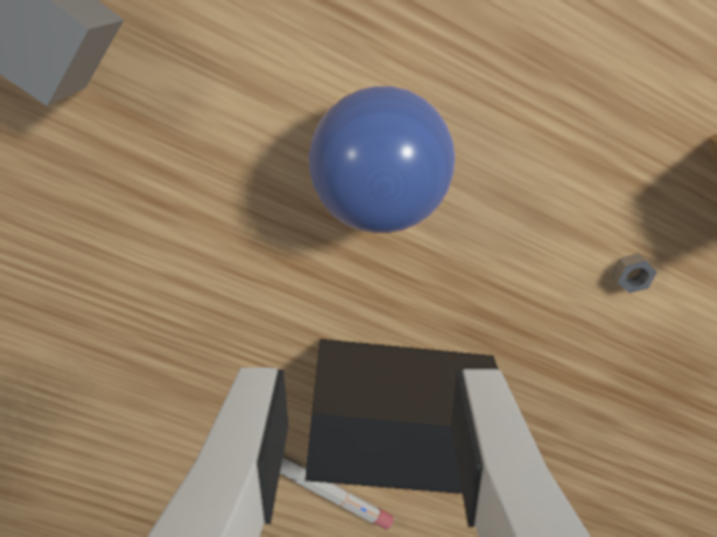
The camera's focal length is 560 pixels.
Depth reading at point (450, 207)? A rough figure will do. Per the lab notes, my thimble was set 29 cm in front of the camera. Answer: 26 cm.
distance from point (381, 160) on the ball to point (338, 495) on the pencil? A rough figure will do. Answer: 23 cm.
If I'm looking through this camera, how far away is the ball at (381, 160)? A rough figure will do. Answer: 19 cm.
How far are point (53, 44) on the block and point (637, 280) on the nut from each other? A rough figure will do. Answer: 27 cm.
